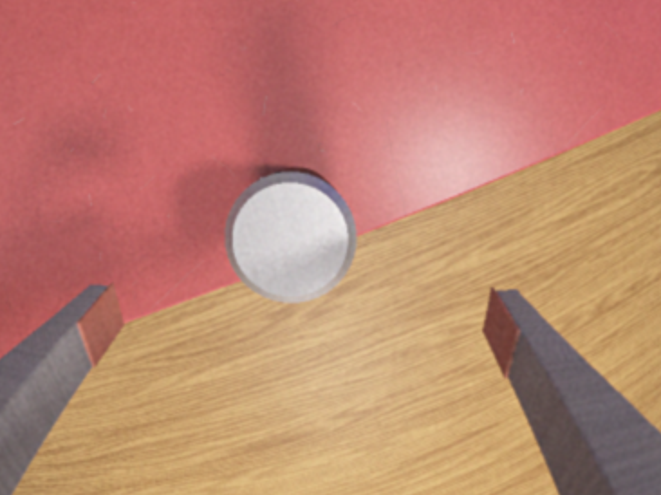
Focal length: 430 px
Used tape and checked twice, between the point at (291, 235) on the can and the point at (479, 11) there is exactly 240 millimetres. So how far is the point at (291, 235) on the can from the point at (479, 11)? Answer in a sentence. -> It's 240 millimetres, as stated.
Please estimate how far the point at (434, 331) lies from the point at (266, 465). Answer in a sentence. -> It comes to 629 millimetres.
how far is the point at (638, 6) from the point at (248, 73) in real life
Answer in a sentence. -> I get 356 millimetres.
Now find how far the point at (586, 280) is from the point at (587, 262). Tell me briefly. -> 54 millimetres
